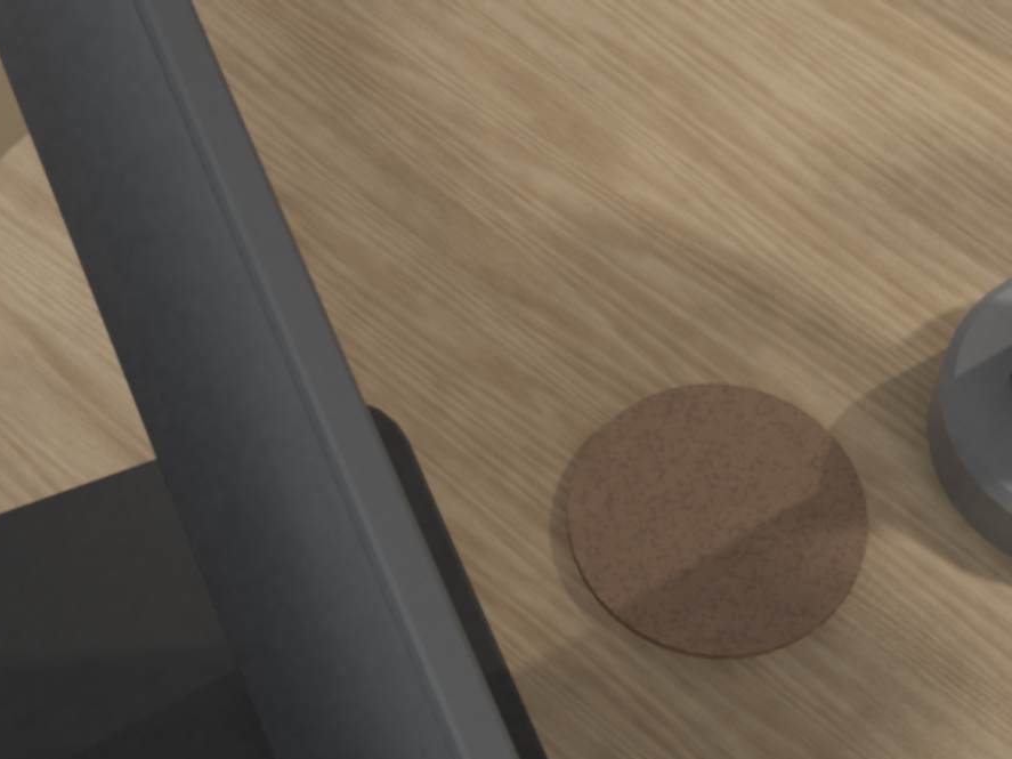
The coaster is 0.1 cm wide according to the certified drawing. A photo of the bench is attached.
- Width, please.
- It looks closer to 0.1 m, so I'd double-check that 0.1 cm.
